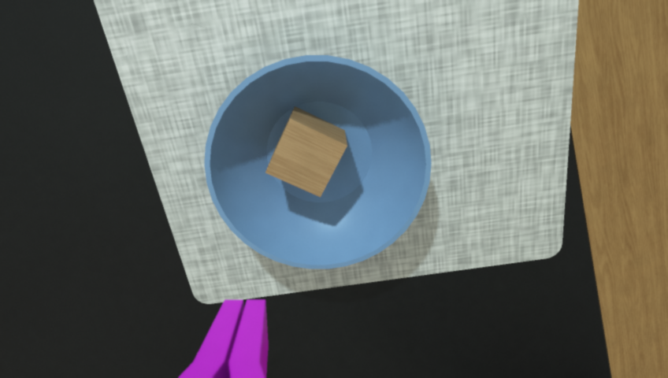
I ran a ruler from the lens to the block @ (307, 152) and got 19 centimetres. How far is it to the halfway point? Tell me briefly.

That would be 9.5 centimetres.

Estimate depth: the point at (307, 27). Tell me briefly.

It's 20 centimetres away.

